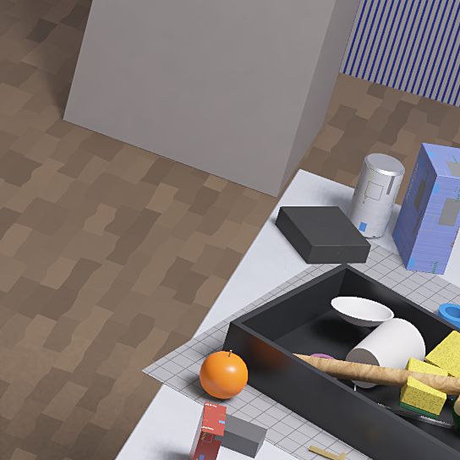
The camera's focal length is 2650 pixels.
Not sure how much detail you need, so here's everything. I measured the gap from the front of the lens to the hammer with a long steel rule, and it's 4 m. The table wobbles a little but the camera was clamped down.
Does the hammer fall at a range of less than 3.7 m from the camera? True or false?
False
